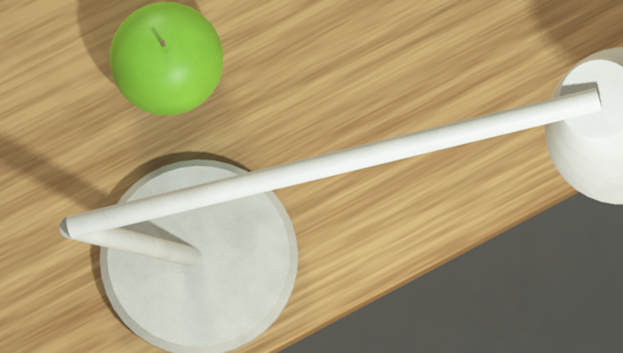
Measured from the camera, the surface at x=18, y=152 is 1.26 m away.
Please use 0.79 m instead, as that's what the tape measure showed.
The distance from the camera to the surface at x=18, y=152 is 0.79 m.
